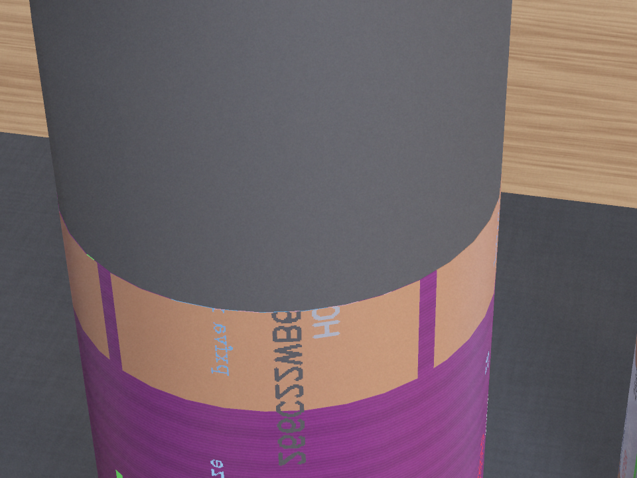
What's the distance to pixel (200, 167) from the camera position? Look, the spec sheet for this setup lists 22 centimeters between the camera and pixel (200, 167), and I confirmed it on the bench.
22 centimeters

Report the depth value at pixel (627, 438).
36.4 centimeters

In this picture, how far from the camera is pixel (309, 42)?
21.1 centimeters

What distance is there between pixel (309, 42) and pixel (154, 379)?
6.7 centimeters

